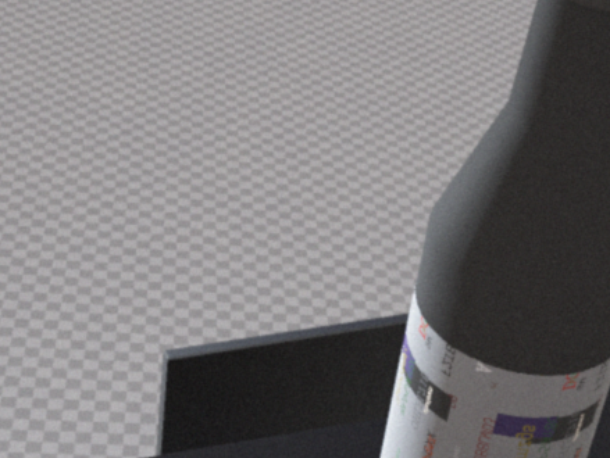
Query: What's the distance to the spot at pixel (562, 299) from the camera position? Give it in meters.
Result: ~0.351 m
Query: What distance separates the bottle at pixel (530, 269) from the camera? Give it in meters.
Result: ~0.349 m
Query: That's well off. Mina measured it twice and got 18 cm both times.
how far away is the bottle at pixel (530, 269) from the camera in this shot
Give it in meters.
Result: 0.18 m
